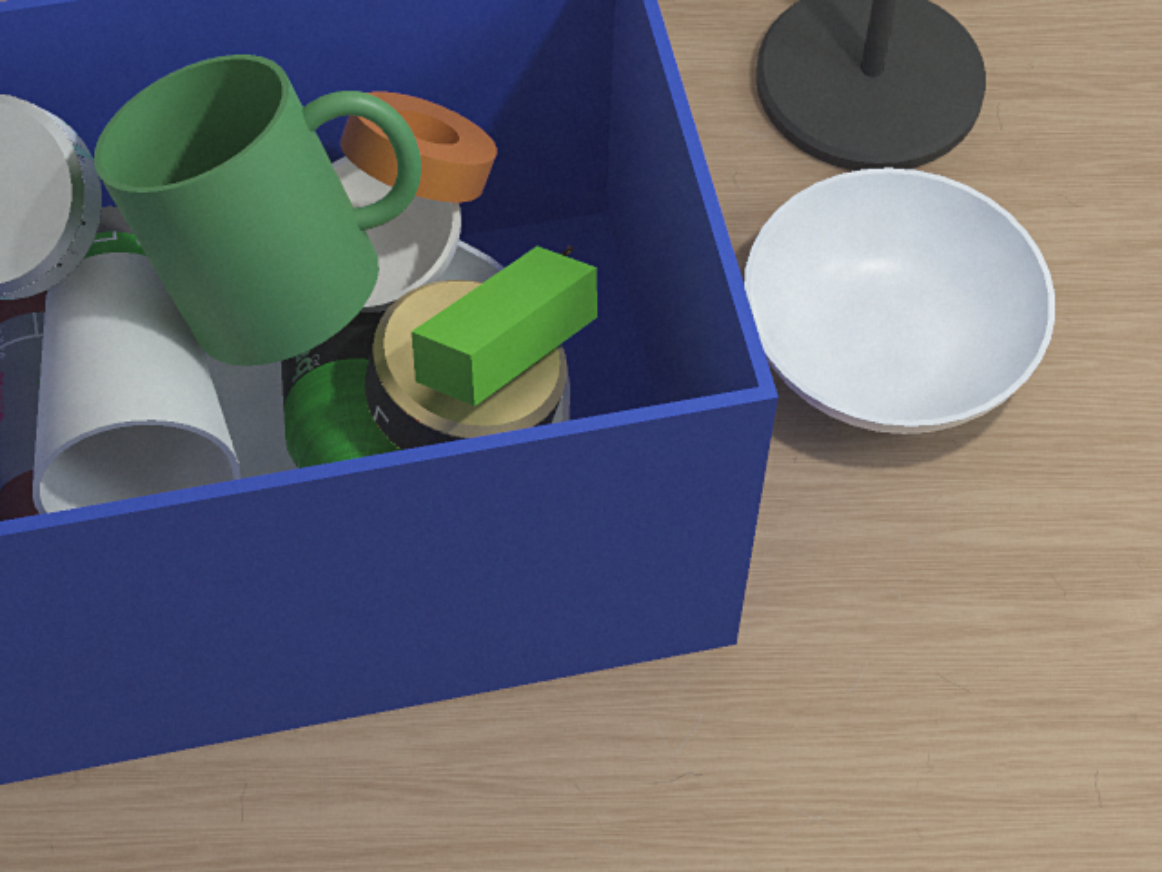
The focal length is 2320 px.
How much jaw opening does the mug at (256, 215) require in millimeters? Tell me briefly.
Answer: Close to 117 mm.
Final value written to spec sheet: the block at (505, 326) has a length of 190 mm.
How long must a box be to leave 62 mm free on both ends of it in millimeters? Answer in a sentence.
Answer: It works out to 314 mm.
